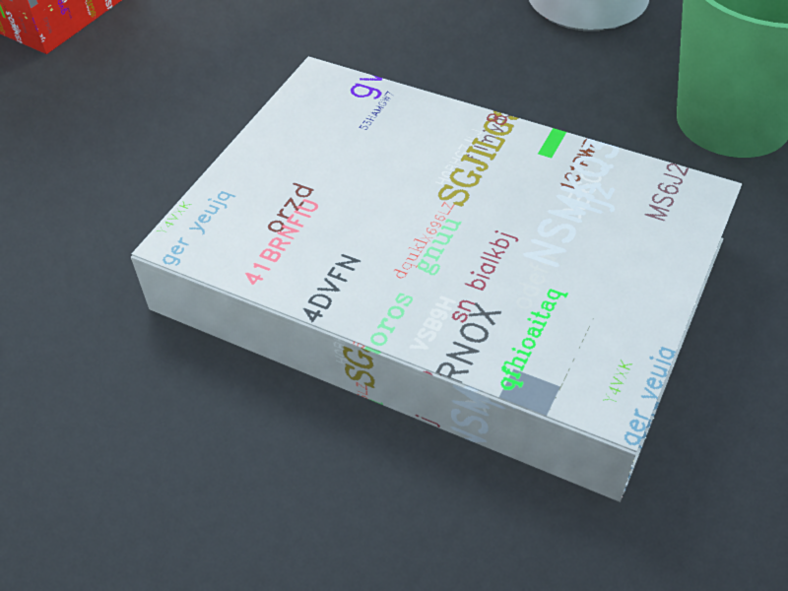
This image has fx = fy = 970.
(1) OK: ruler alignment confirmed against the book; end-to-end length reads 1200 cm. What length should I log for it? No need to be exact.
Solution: Roughly 21 cm. The 1200 cm figure must have the wrong number or unit.
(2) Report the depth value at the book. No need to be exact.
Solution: 38 cm.
